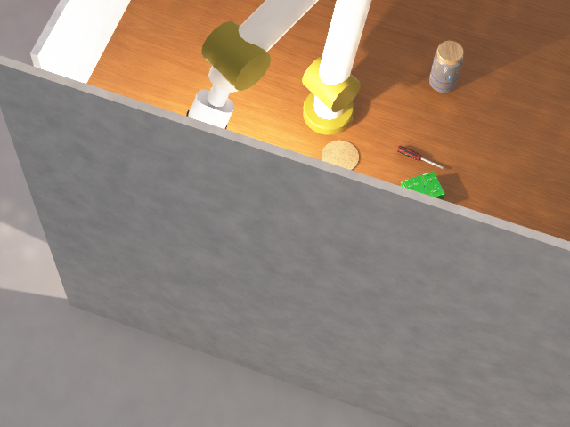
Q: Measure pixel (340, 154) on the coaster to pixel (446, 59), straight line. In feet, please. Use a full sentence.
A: Pixel (340, 154) on the coaster and pixel (446, 59) are 1.2 ft apart.
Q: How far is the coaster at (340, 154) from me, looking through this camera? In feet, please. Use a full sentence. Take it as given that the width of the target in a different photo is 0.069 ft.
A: The distance between the lens and the coaster at (340, 154) is 10.1 ft.
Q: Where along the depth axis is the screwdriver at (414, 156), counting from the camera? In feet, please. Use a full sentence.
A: The scene depth at the screwdriver at (414, 156) is 10.1 ft.
